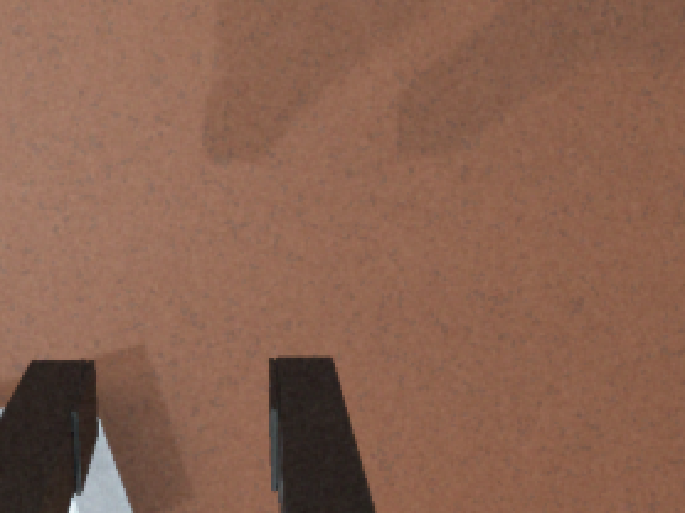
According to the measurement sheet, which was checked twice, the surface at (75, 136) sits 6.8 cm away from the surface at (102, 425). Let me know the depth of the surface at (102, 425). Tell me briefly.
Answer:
The depth is 23.8 cm.
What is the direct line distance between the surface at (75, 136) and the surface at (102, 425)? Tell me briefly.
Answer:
The stated value is 6.8 cm.
